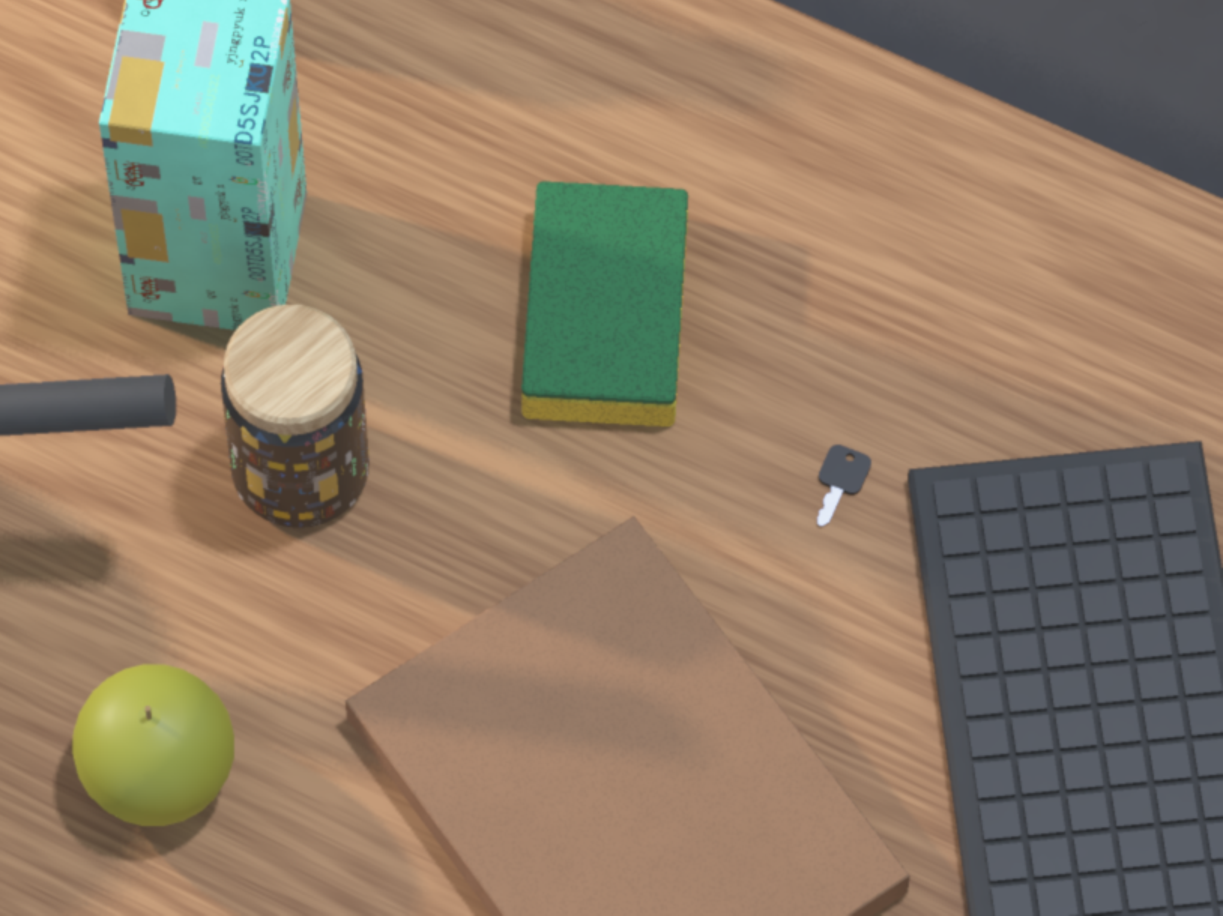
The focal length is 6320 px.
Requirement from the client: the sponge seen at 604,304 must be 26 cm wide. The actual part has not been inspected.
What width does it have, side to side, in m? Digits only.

0.07

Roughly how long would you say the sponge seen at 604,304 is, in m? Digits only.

0.11

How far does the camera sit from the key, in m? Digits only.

2.78

